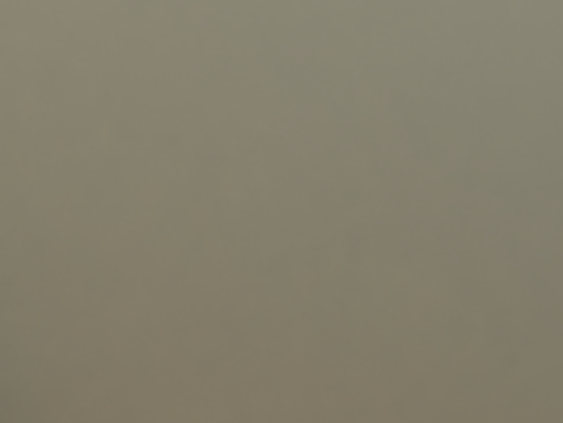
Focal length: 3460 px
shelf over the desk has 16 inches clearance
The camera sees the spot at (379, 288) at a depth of 26 inches.
